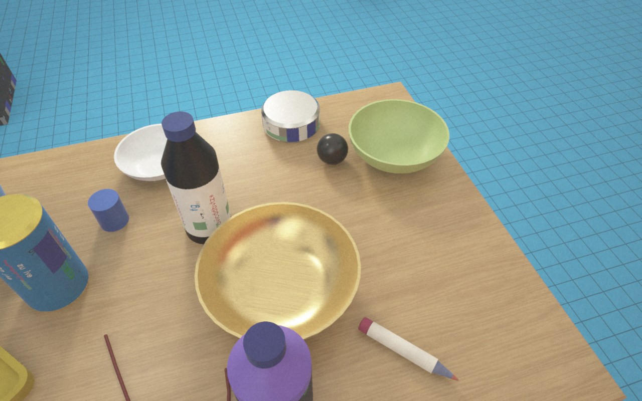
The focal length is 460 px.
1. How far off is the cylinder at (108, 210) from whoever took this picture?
Approx. 53.8 centimetres.
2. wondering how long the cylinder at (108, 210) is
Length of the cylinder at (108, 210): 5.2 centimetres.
5.2 centimetres.
